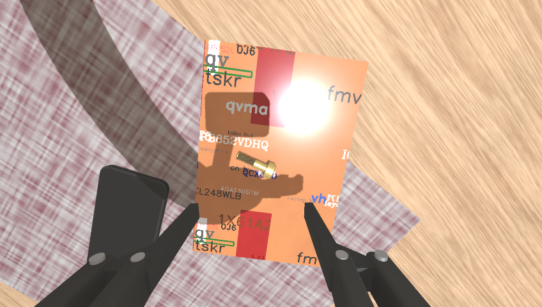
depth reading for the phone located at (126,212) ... 21.3 cm
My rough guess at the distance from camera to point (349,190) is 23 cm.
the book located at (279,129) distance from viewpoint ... 18.1 cm
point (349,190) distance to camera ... 21.3 cm
